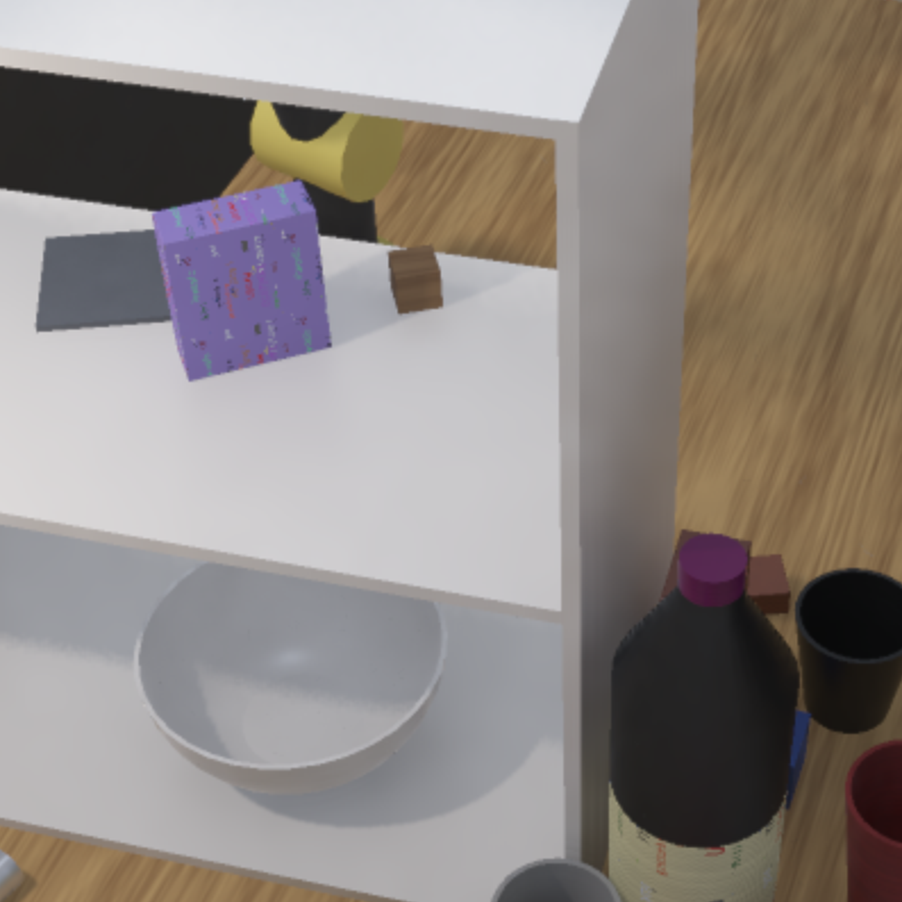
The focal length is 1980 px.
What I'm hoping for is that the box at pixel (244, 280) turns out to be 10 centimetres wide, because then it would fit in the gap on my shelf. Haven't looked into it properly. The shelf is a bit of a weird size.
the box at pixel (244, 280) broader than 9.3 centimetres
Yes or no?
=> no
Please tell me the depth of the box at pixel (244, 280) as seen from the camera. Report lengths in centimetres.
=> 98.5 centimetres
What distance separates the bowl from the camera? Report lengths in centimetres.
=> 121.7 centimetres
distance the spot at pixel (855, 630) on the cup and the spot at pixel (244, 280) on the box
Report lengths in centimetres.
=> 44.7 centimetres
